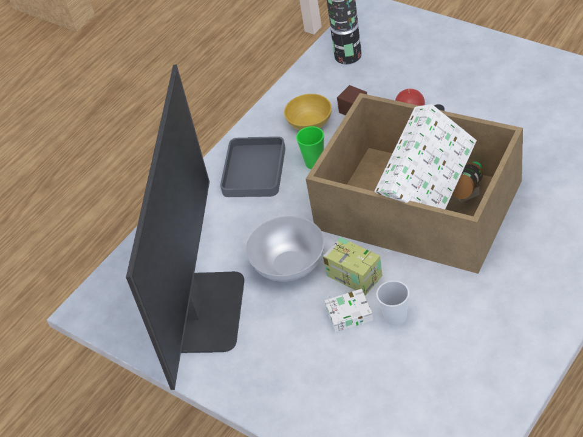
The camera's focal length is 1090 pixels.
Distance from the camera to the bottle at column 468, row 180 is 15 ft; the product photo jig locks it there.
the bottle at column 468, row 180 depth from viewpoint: 15 ft
